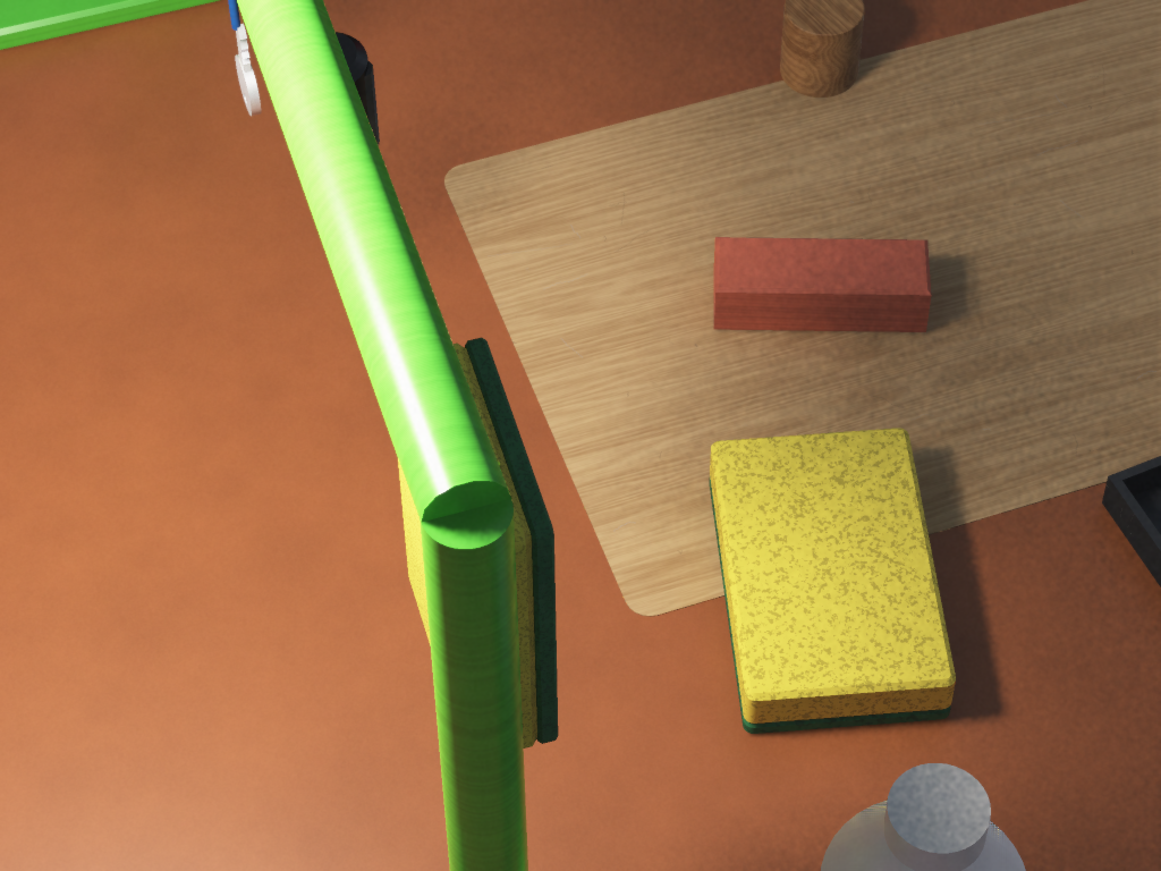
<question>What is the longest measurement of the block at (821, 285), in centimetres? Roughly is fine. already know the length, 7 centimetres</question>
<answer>7 centimetres</answer>
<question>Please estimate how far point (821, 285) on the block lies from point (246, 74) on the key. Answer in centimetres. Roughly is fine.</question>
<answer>approximately 21 centimetres</answer>
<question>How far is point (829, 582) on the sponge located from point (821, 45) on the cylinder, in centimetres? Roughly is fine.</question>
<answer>approximately 22 centimetres</answer>
